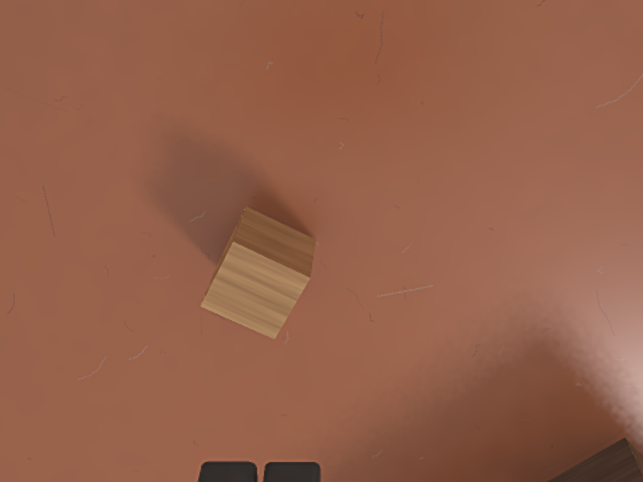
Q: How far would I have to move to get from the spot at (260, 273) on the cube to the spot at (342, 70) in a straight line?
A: 1.9 inches.
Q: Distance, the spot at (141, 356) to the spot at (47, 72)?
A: 3.1 inches.
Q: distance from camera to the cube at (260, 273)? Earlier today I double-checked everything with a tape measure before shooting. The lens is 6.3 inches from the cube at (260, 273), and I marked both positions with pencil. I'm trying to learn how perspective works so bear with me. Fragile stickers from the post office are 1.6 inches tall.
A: 6.3 inches.
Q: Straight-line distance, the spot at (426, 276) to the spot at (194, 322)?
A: 2.5 inches.
